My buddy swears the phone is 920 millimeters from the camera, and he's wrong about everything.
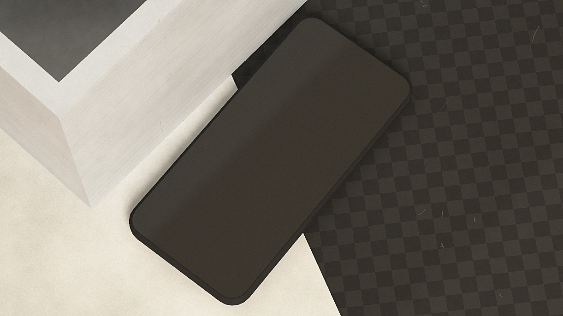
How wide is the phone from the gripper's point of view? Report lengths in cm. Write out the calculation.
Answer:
Distance ≈ 84.2 cm
Edges: (217, 113), (326, 203)
Span in pixels = √((326 - 217)² + (203 - 113)²) = 141 px
Focal length ≈ 1600 px
True span = distance · span in pixels / focal length = 84.2 · 141 / 1600 = 7.4 cm
